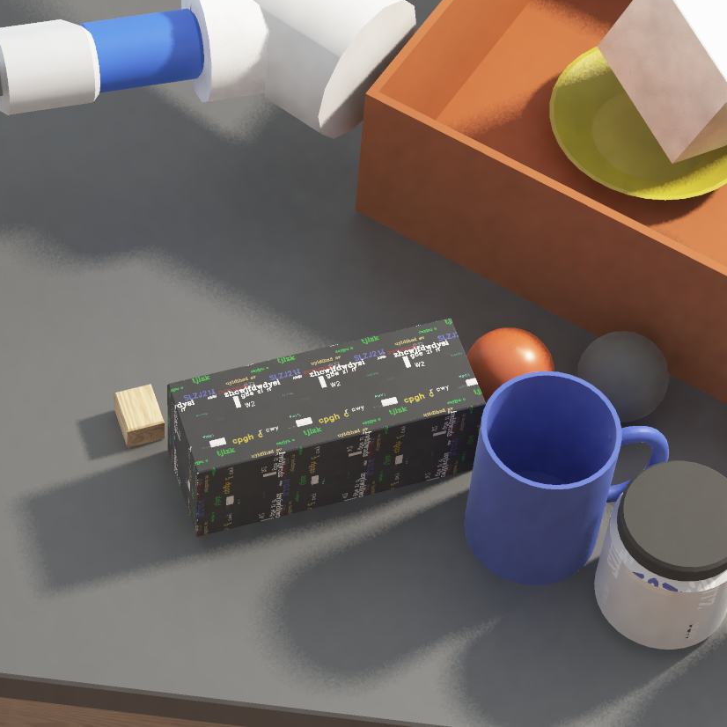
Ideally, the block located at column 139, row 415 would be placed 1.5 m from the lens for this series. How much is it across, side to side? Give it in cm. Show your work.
Distance from the camera: about 163.4 cm
Endpoints: (119, 420), (159, 410)
Size in the image = sqrt((159 - 119)^2 + (420 - 410)^2) = 41 px
Focal length: about 2640 px
Physical size = distance from the camera * size in the image / focal length = 163.4 * 41 / 2640 = 2.5 cm
